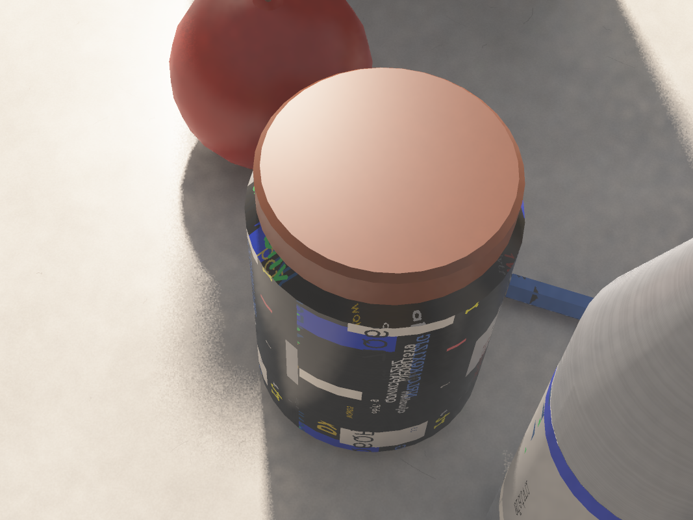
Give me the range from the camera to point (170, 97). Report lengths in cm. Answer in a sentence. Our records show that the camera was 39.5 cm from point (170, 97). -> It's 39.5 cm away.
